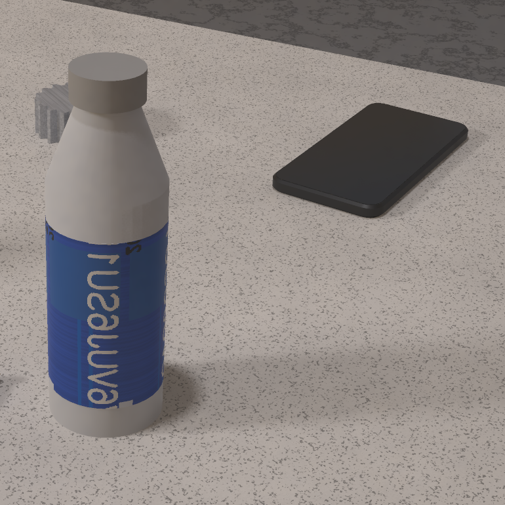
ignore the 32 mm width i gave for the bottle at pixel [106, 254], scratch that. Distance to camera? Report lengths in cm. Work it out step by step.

Actual span ≈ 4.8 cm
Edges: (46, 245), (167, 245)
Apparent span = 167 - 46 = 121 px
Focal length ≈ 1280 px
Distance = focal length × actual span / apparent span = 1280 × 4.8 / 121 = 50.8 cm
